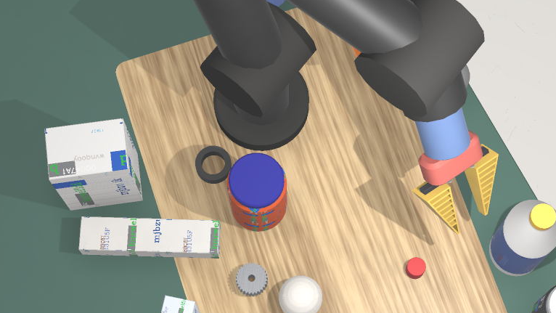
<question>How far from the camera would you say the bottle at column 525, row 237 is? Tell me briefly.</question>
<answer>Looks like 5.1 ft.</answer>
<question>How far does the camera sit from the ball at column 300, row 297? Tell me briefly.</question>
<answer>5.4 ft.</answer>
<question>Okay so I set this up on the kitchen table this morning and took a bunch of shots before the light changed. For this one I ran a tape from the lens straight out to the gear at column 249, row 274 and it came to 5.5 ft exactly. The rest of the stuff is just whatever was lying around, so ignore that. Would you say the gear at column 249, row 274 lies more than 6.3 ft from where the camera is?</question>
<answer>No</answer>
